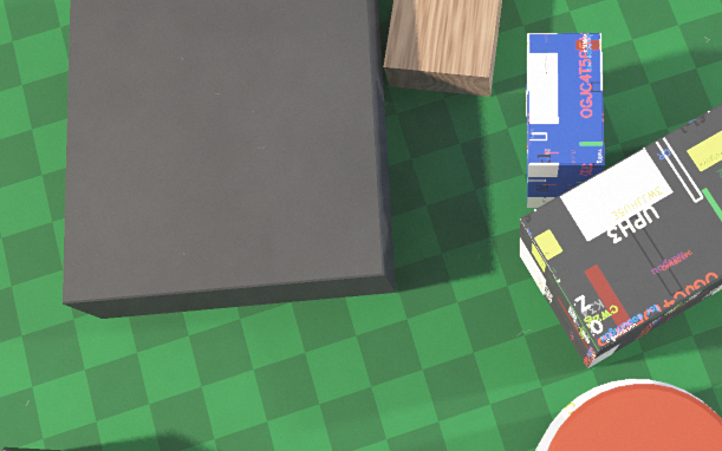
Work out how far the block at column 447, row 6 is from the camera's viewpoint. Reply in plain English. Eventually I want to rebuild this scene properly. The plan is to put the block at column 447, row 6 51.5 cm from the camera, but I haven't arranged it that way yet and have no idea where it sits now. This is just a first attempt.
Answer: 50.7 cm, roughly.
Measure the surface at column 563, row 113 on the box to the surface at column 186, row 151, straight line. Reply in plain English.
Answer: Around 17.2 cm.
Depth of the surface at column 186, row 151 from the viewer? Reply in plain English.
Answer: The depth is 48.6 cm.
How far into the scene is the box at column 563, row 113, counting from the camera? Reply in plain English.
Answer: Roughly 43.7 cm from the viewpoint.
